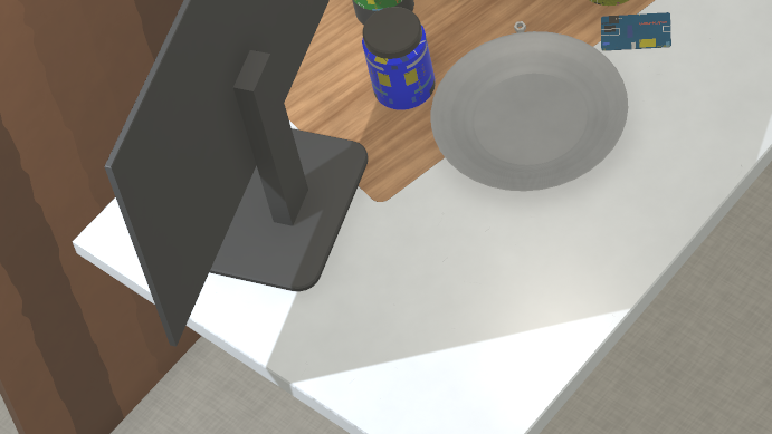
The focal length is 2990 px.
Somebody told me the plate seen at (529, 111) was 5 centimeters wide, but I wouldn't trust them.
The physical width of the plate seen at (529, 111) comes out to 24 centimeters.
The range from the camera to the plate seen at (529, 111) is 364 centimeters.
